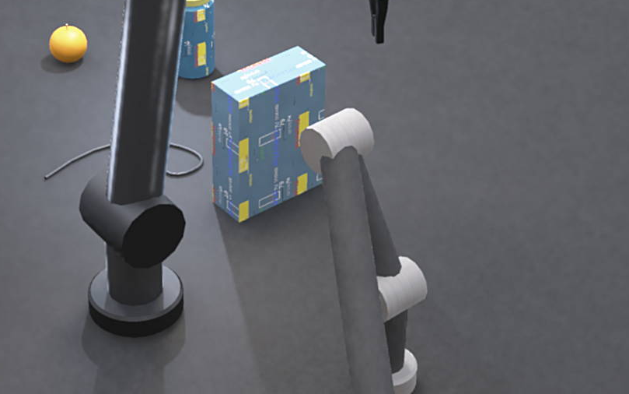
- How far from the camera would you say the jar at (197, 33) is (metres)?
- 2.7 m
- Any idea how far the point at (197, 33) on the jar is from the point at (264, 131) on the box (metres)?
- 0.36 m
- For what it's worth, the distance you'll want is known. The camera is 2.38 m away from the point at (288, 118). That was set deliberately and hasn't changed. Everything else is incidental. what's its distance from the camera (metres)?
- 2.38 m
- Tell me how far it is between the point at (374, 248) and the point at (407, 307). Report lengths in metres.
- 0.08 m
